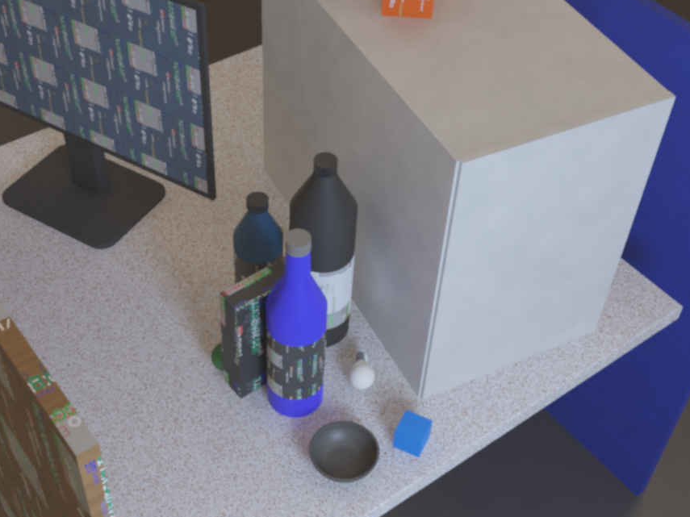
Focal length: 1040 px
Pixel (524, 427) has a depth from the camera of 2.2 m.
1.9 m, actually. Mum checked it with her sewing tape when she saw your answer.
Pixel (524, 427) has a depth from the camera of 1.9 m.
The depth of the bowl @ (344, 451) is 1.2 m.
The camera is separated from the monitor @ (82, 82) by 1.3 m.
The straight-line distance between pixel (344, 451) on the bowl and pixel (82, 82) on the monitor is 0.6 m.
